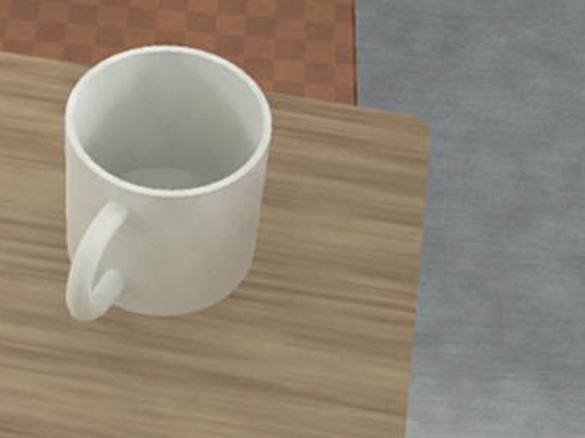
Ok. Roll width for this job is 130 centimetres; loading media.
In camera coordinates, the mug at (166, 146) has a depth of 69 centimetres.
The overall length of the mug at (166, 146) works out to 12 centimetres.
